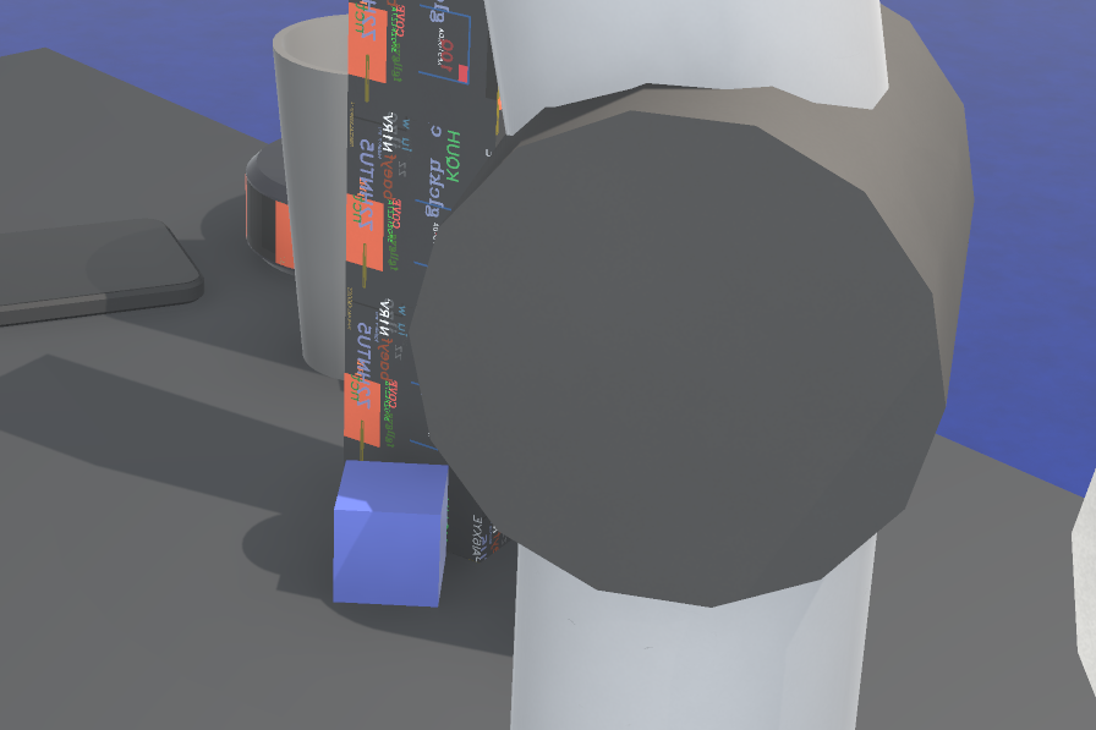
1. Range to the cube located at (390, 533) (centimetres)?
66
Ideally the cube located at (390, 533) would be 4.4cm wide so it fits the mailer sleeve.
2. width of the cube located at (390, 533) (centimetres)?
3.1
